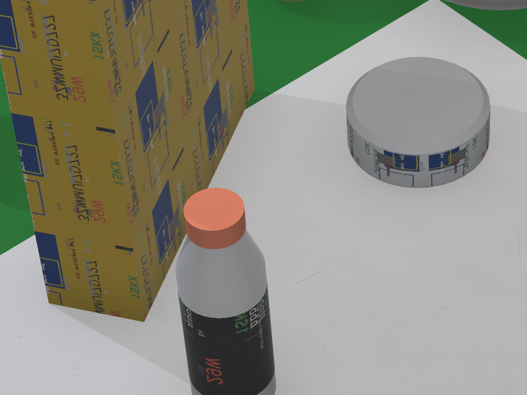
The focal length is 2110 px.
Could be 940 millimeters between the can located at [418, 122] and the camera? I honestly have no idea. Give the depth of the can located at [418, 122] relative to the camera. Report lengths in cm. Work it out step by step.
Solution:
True span ≈ 8.3 cm
Endpoints: (347, 122), (489, 122)
Span in the image = 489 - 347 = 142 px
Depth = focal length · true span / span in the image = 2110 · 8.3 / 142 = 123.3 cm
